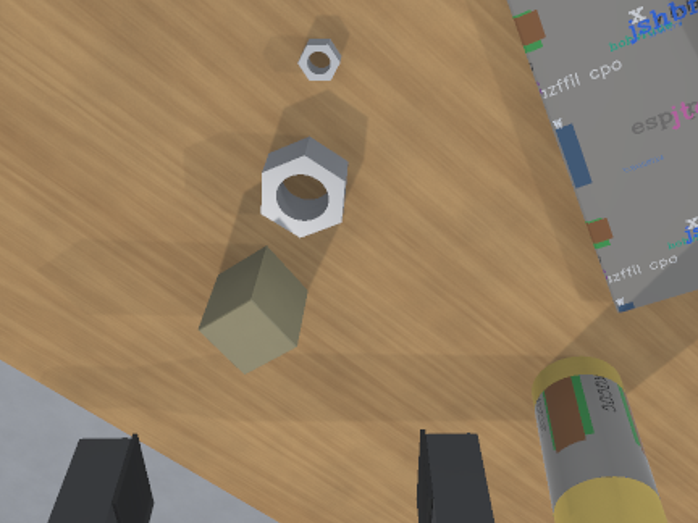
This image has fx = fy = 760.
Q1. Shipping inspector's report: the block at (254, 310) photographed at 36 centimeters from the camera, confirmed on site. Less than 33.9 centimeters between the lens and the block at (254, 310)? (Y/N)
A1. N

